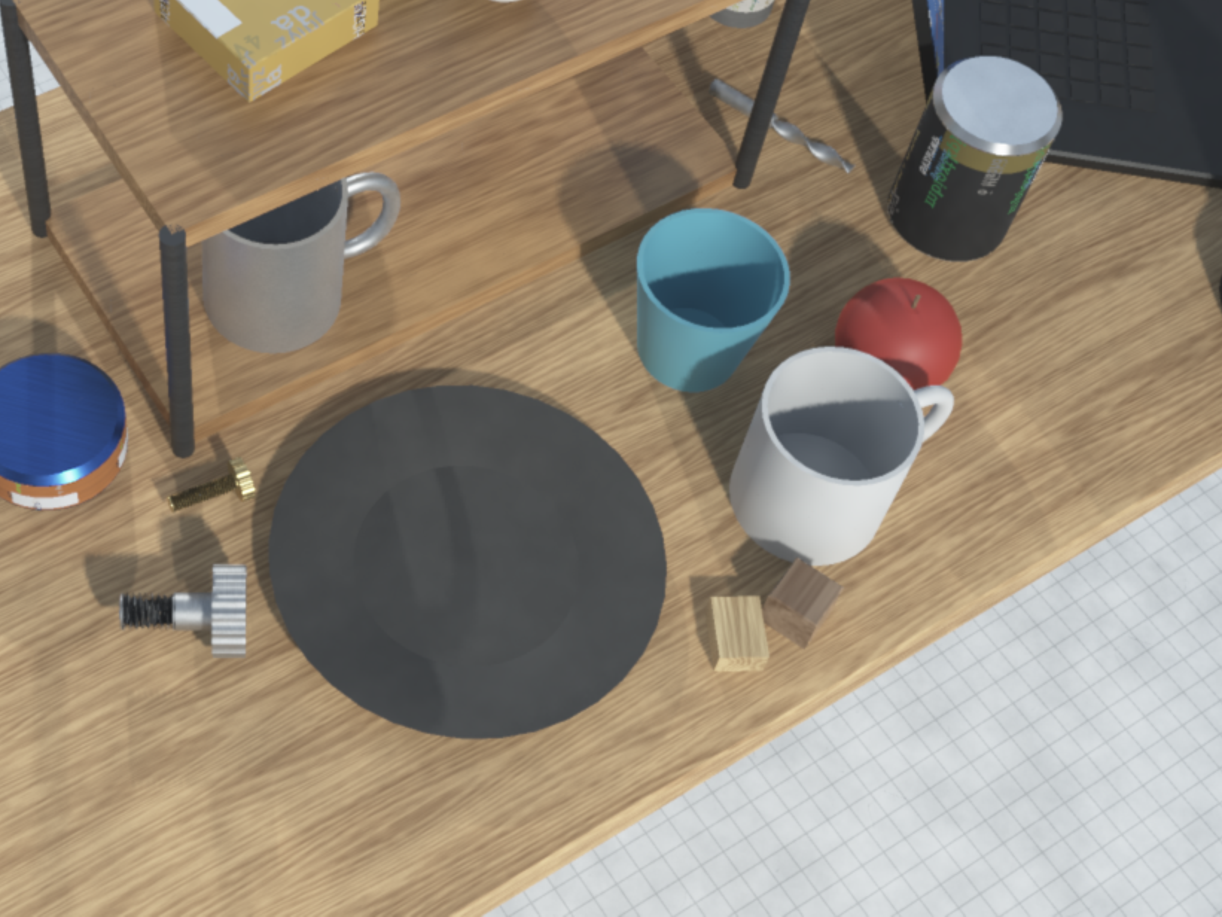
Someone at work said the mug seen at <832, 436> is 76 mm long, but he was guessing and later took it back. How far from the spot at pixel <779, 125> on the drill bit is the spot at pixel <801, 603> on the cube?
346 mm
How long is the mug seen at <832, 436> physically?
118 mm
